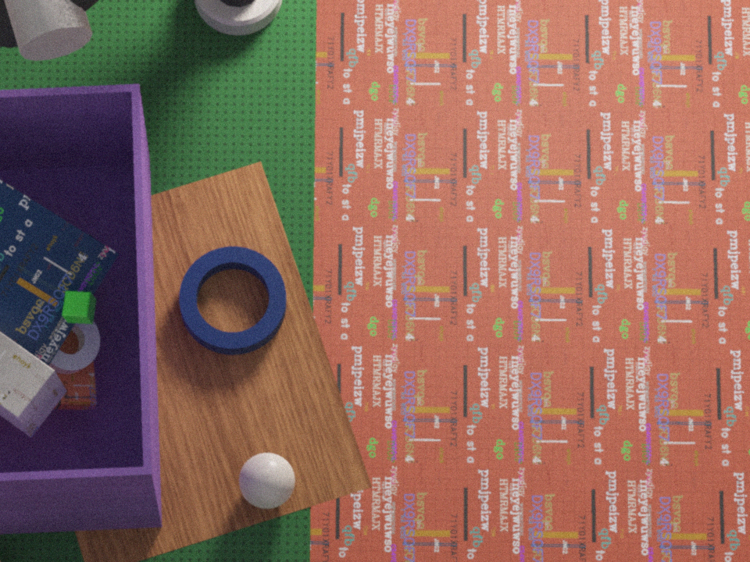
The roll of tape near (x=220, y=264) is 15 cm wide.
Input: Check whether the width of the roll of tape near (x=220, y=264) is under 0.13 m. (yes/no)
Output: No.
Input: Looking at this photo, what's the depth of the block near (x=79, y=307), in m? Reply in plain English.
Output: The block near (x=79, y=307) has a depth from the camera of 4.53 m.
